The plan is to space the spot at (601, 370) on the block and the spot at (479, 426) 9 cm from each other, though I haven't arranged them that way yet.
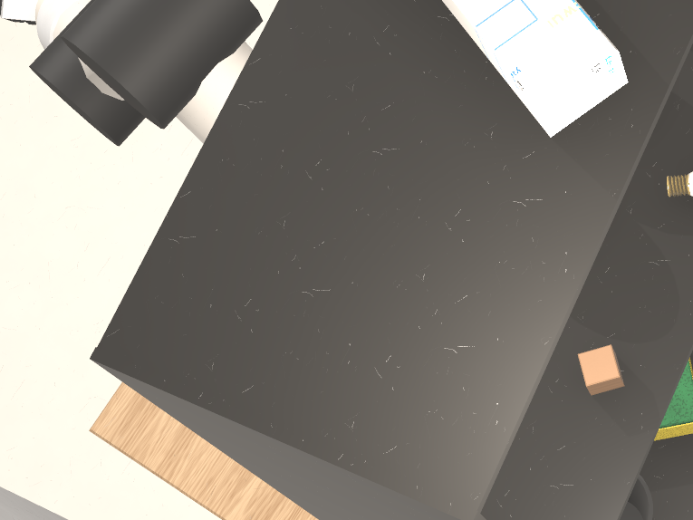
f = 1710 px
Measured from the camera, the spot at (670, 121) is 111 cm away.
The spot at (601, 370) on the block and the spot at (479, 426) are 28 cm apart.
